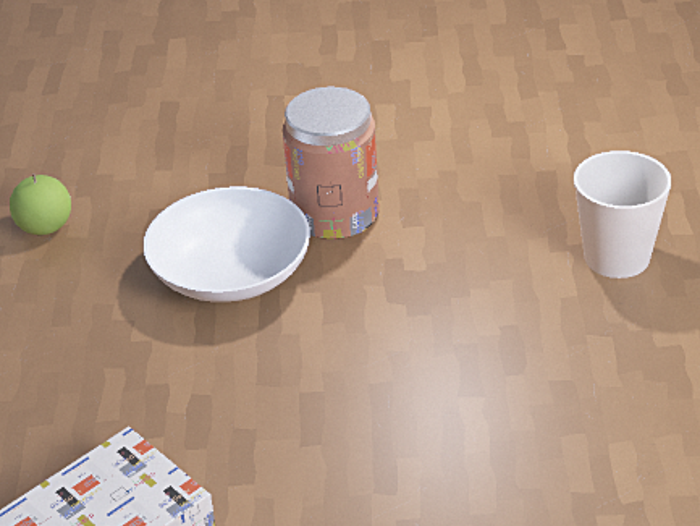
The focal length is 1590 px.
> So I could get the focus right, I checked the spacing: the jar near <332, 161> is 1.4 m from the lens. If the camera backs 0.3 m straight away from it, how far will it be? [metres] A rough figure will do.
1.7
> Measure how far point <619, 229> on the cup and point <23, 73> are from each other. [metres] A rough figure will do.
0.7
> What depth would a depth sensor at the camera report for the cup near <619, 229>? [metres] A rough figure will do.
1.4
